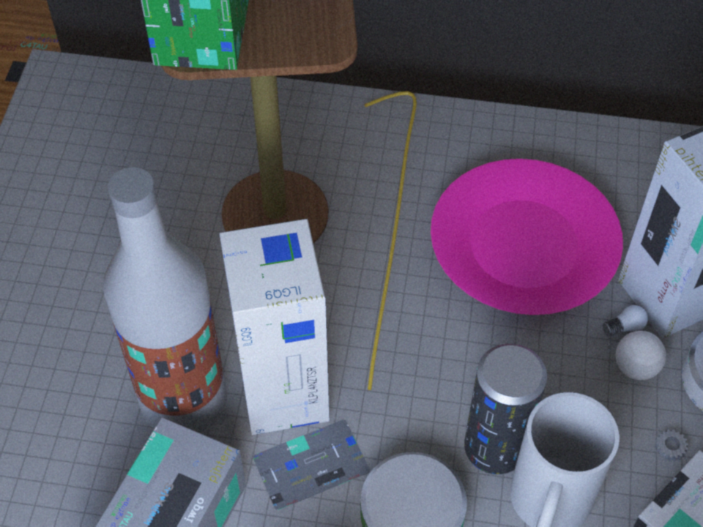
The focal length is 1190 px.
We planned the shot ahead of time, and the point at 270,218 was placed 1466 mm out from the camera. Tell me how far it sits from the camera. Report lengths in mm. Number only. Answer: 1466
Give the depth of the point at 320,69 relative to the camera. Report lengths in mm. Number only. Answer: 1128
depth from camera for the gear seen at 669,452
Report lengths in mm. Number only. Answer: 1291
